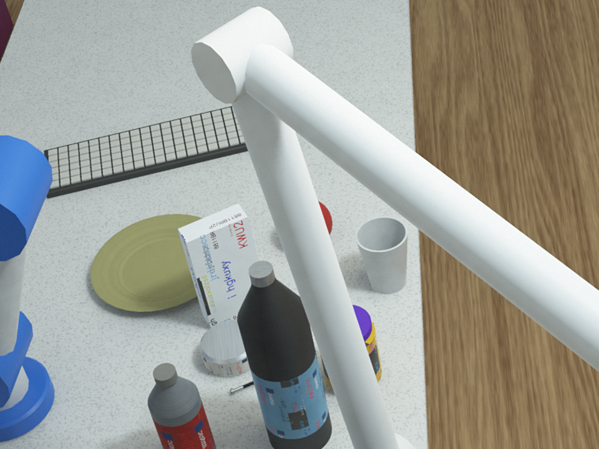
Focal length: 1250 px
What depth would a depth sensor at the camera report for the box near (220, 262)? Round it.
Roughly 6 ft
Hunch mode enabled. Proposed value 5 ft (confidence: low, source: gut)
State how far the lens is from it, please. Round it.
Roughly 6 ft
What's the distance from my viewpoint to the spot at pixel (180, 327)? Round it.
Roughly 6 ft
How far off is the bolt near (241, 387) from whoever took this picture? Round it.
Roughly 6 ft
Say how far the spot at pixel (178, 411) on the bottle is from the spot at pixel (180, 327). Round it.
Roughly 1 ft
